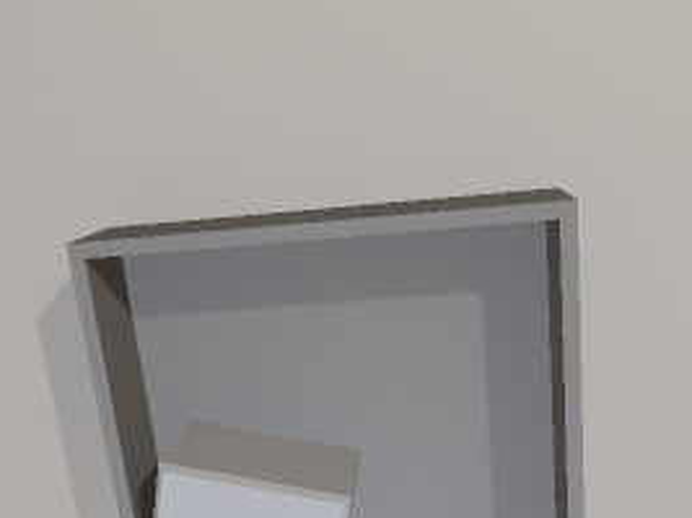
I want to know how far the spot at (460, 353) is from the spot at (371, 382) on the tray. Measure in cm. 1.9
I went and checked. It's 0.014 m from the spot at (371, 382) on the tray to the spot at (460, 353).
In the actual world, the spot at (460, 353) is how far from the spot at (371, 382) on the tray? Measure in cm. 1.4
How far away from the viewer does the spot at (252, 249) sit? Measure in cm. 11.4
